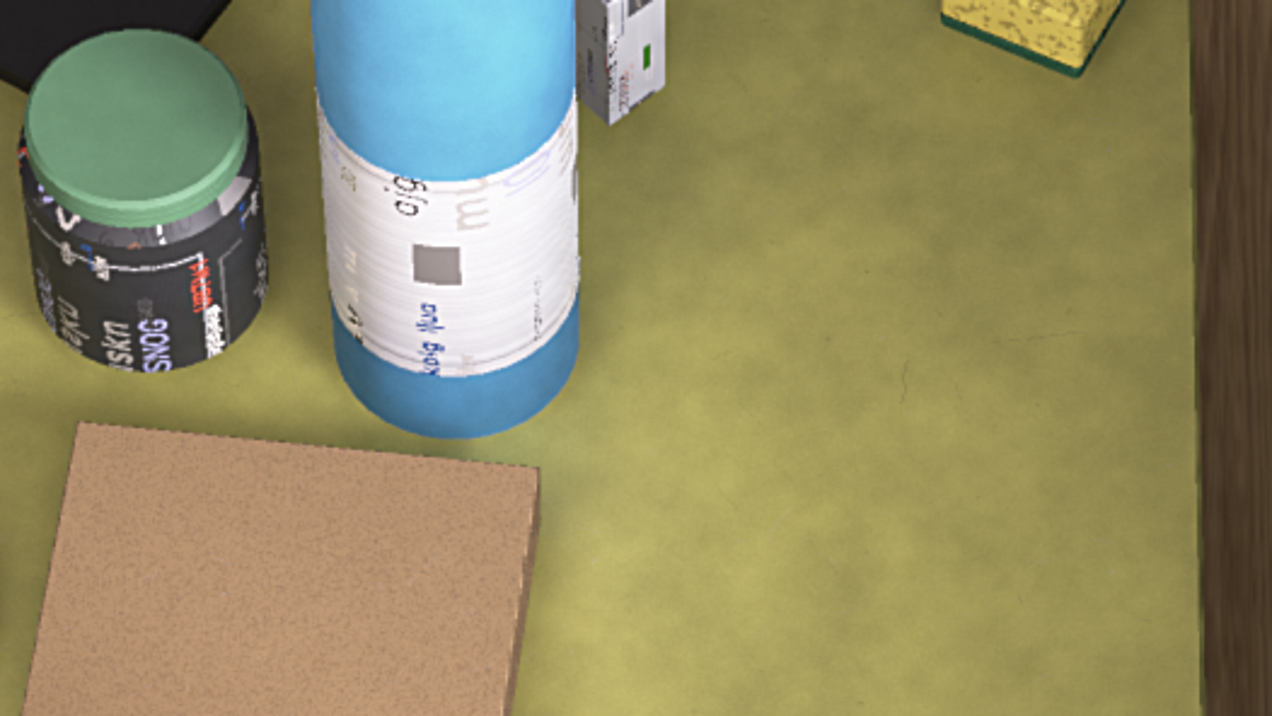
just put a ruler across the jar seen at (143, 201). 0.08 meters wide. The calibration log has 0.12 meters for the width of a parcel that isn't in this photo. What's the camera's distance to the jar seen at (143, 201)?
approx. 2.34 meters
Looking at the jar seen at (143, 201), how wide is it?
0.08 meters
